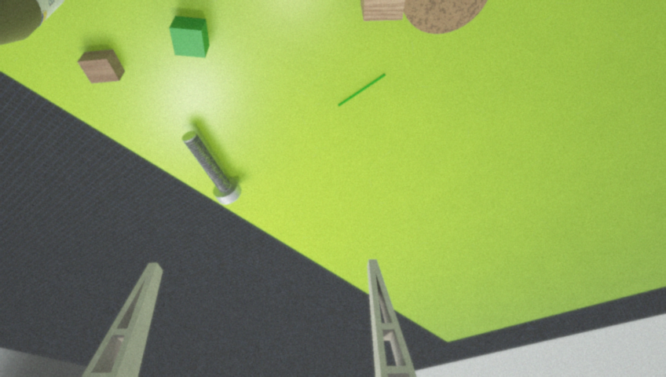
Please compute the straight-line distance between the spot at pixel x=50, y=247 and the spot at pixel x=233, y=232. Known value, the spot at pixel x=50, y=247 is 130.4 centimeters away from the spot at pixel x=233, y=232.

130.4 centimeters

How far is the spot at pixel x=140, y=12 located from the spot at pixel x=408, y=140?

39.7 centimeters

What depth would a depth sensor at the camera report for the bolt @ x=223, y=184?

62 centimeters

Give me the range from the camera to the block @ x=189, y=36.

43 centimeters

